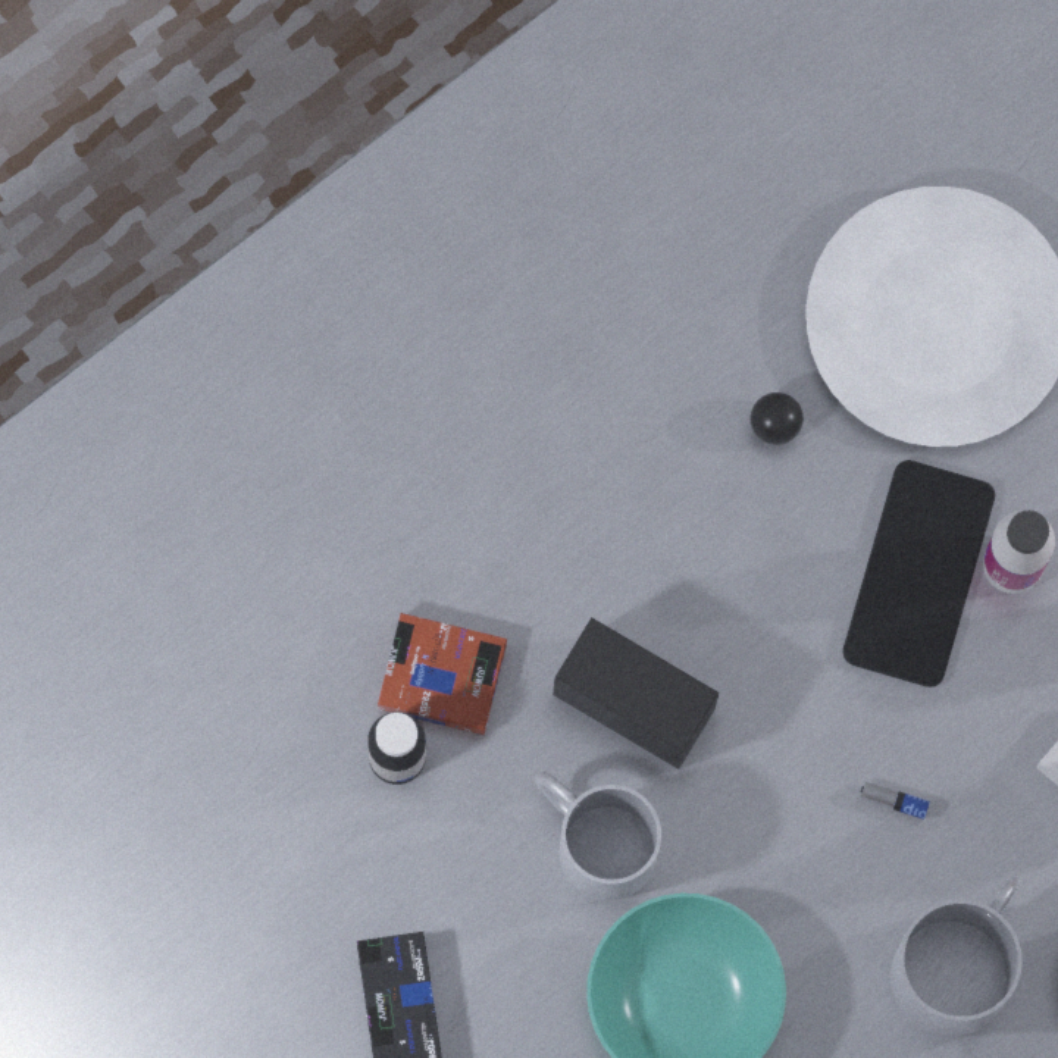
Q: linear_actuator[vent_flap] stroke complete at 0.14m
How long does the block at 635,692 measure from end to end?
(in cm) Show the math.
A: Distance ≈ 488.5 cm
Opposite edges: (568, 653), (700, 731)
Size in pixels = √((700 - 568)² + (731 - 653)²) = 153 px
Focal length ≈ 6690 px
Actual size = distance × size in pixels / focal length = 488.5 × 153 / 6690 = 11.2 cm
